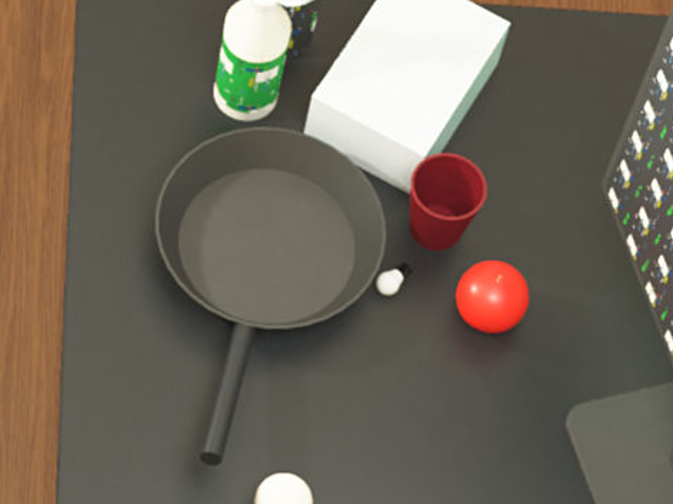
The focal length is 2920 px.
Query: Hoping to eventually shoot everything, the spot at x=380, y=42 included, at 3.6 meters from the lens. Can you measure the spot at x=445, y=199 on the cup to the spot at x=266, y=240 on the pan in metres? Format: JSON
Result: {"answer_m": 0.2}
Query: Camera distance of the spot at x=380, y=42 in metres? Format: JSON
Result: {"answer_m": 3.11}
